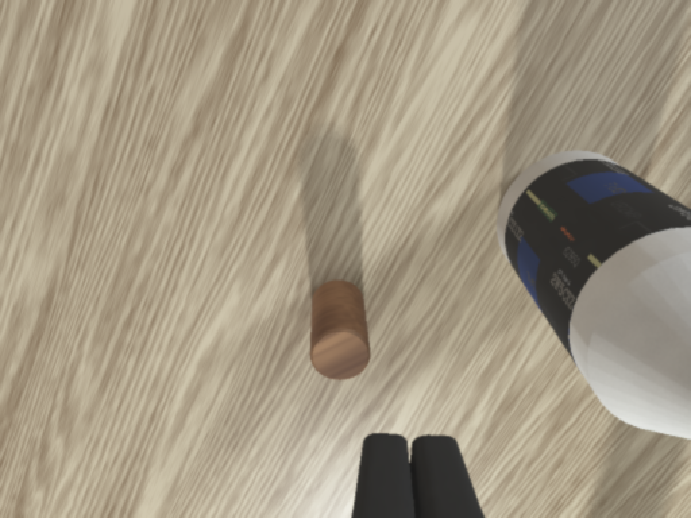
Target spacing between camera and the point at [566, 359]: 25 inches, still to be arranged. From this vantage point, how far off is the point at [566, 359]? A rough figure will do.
13 inches
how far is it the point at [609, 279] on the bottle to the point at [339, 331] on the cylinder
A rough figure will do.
4 inches
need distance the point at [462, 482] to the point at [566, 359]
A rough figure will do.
10 inches
